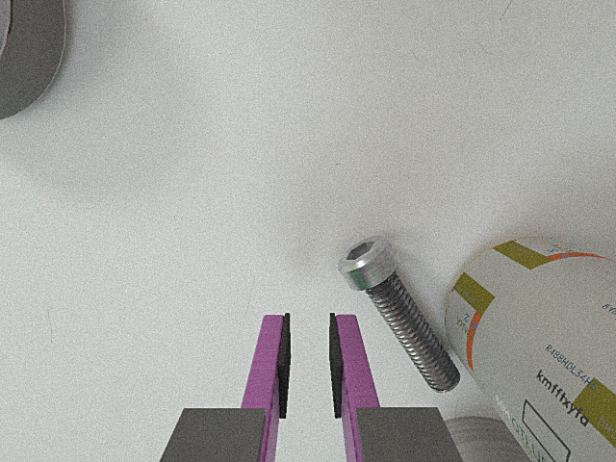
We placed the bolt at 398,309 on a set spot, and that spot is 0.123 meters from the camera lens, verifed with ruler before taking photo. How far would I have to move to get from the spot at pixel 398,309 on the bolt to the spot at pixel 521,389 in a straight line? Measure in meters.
0.043
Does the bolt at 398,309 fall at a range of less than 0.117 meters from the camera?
Nope
